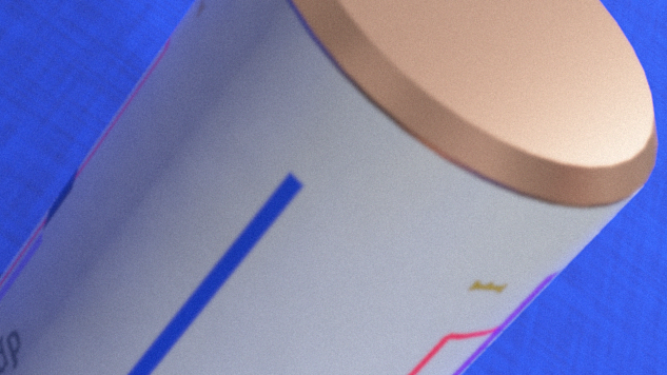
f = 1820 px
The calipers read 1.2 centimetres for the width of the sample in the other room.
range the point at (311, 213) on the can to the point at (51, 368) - 6 centimetres
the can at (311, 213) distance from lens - 27 centimetres
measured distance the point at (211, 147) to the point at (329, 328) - 3 centimetres
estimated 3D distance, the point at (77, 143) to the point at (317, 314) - 12 centimetres
